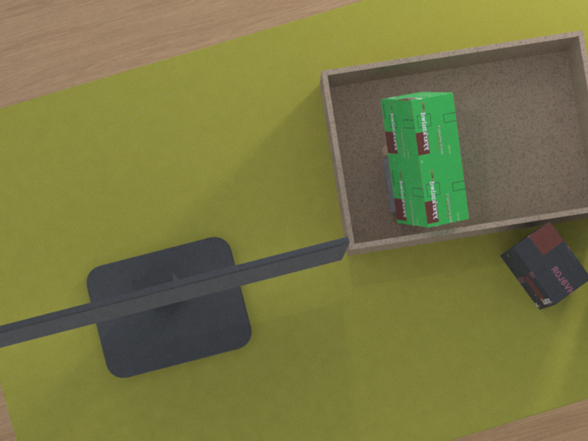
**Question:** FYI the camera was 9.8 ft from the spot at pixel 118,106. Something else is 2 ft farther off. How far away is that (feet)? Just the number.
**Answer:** 11.8

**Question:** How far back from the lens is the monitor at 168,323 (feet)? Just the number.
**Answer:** 9.7

